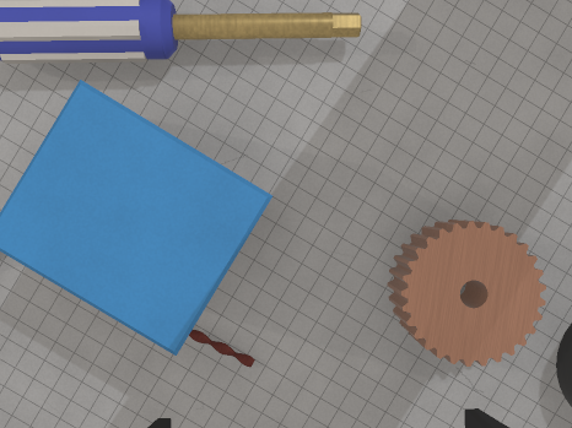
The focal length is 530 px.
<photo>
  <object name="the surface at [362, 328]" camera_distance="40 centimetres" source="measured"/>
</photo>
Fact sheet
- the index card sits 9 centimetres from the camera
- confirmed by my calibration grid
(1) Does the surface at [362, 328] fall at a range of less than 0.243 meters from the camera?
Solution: no
